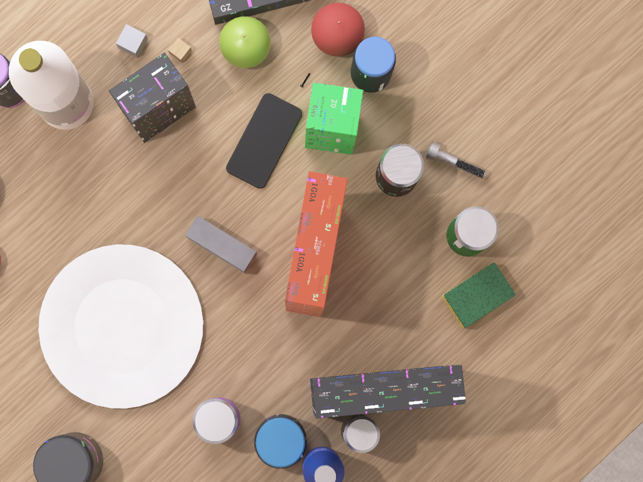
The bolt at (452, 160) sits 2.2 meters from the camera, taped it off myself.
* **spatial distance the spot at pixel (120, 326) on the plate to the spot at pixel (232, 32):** 0.48 meters
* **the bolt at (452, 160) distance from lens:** 2.2 meters
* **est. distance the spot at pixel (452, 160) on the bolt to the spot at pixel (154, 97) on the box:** 0.47 meters
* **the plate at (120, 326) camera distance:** 2.19 meters
